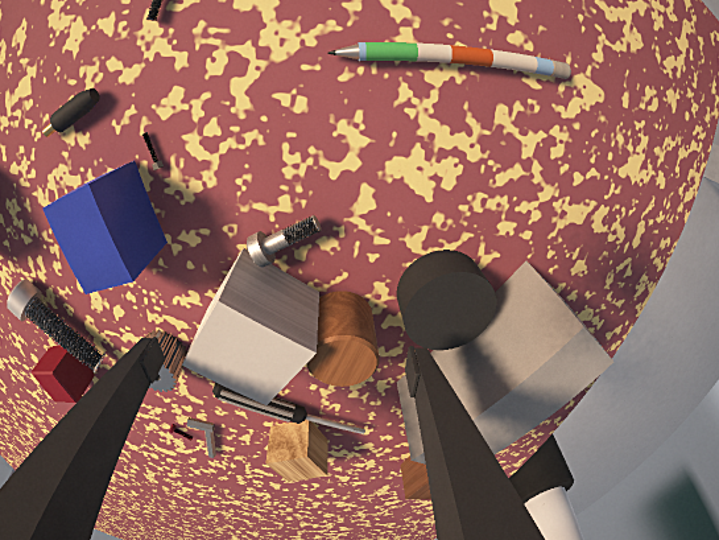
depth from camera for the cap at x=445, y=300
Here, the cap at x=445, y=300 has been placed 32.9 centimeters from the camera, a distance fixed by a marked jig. 32.9 centimeters
